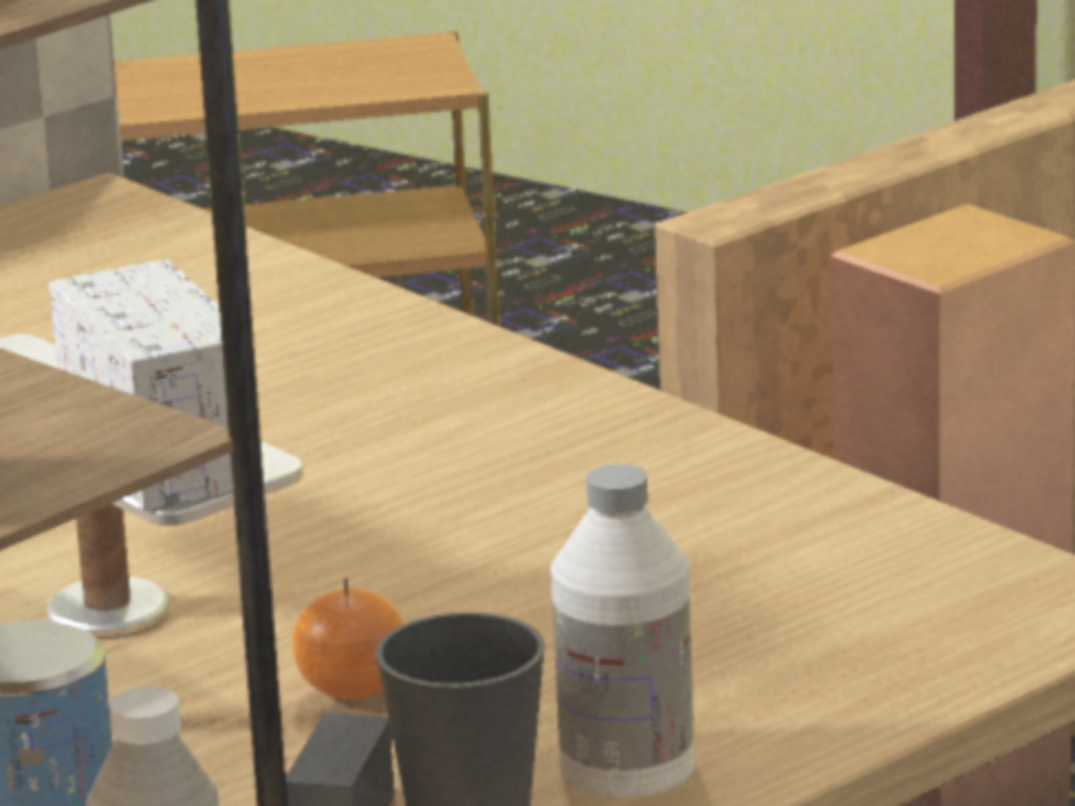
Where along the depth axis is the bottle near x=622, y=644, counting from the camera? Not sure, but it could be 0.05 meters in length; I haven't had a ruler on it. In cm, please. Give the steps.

Actual size ≈ 16.6 cm
Opposite edges: (615, 465), (628, 795)
Apparent size = sqrt((628 - 615)^2 + (795 - 465)^2) = 330 px
Focal length ≈ 4200 px
Distance = focal length * actual size / apparent size = 4200 * 16.6 / 330 = 211.3 cm
